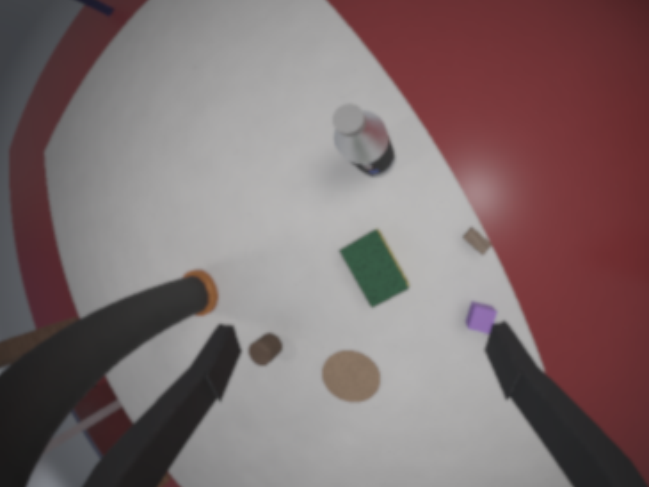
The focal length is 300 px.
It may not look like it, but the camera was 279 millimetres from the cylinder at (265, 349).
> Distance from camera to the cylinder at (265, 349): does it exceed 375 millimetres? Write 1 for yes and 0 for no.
0
